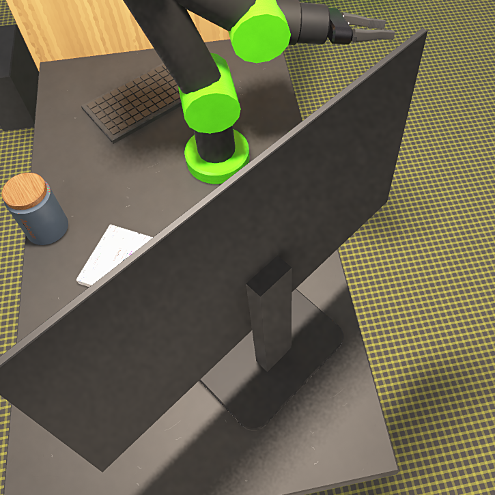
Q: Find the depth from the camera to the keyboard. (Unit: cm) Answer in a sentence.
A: The keyboard is at a depth of 125.2 centimetres.
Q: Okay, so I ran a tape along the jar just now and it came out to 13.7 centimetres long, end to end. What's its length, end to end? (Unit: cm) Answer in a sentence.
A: The longest visible dimension of the jar is 13.7 centimetres.
